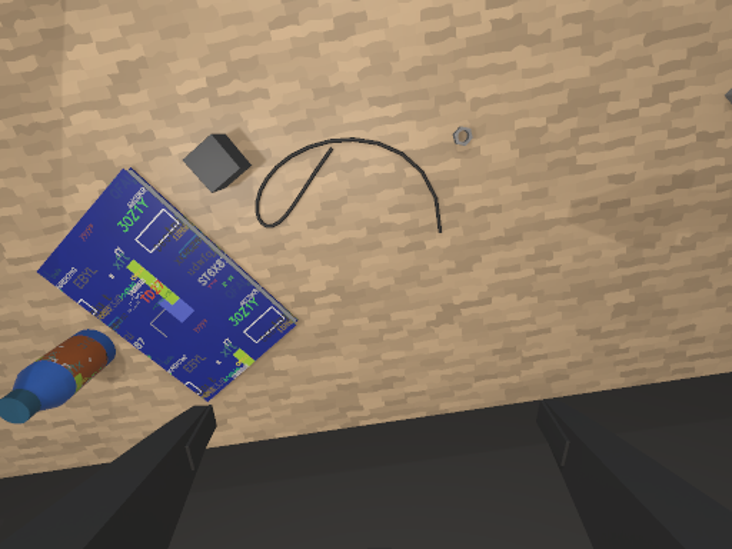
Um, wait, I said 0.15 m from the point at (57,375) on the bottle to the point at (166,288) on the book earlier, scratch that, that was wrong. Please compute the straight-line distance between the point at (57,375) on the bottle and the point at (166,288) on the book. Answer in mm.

129 millimetres

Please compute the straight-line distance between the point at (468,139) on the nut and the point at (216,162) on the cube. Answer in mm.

238 millimetres or so.

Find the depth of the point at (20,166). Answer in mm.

It's 369 millimetres away.

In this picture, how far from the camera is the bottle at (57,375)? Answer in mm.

Depth: 366 millimetres.

